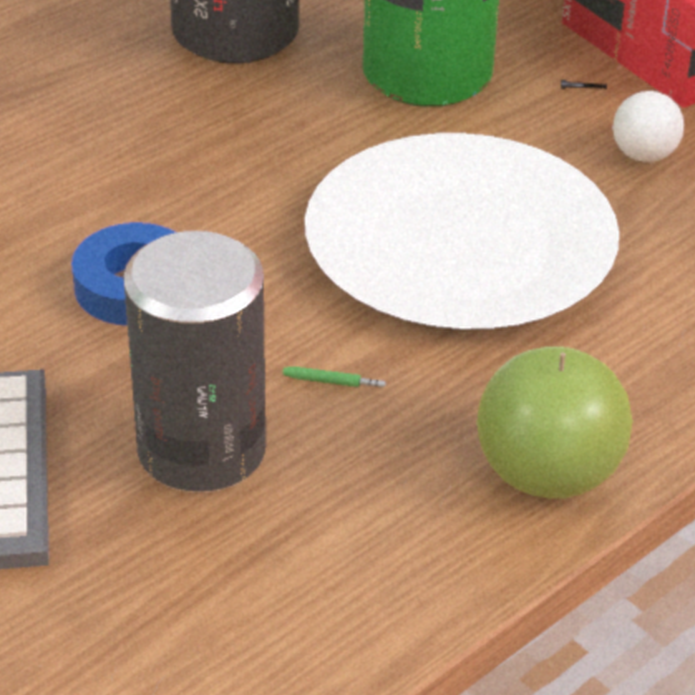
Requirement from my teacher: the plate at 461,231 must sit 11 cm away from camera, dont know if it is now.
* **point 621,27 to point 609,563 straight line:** 44 cm
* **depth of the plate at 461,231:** 113 cm
